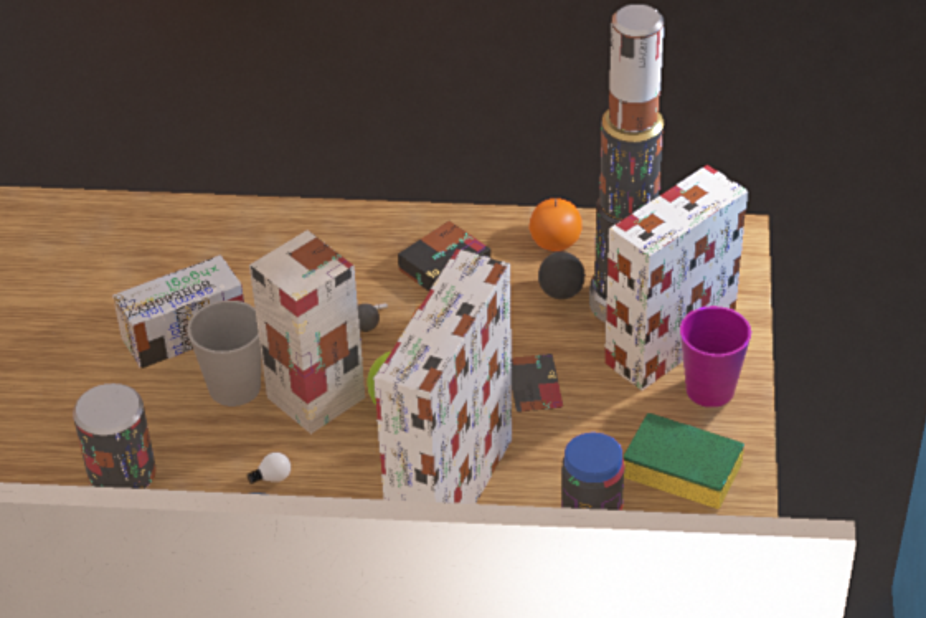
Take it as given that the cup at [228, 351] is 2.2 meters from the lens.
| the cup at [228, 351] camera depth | 2.2 meters |
